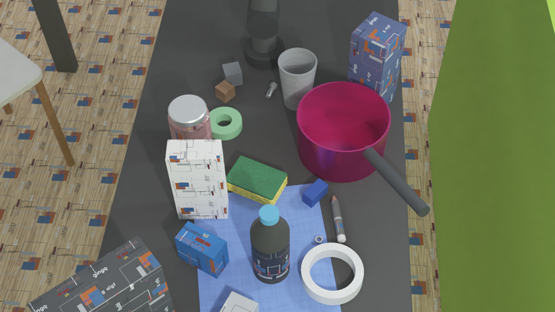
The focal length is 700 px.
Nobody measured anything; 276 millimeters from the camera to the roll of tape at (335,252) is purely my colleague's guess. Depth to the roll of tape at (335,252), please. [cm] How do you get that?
Real size: about 10.2 cm
Edges: (301, 273), (363, 273)
Size in pixels = 363 - 301 = 62 px
Distance = focal length * real size / size in pixels = 700 * 10.2 / 62 = 115.2 cm
